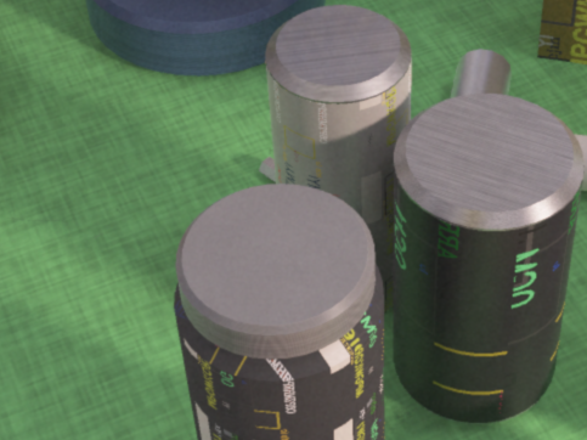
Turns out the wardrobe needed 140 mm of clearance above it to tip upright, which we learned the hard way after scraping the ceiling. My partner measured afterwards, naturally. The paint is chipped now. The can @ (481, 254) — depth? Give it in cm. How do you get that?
Real span ≈ 6.3 cm
Edge pixels: (394, 258), (571, 259)
Span in the image = sqrt((571 - 394)^2 + (259 - 258)^2) = 177 px
Focal length ≈ 1340 px
Depth = focal length * real span / span in the image = 1340 * 6.3 / 177 = 47.7 cm
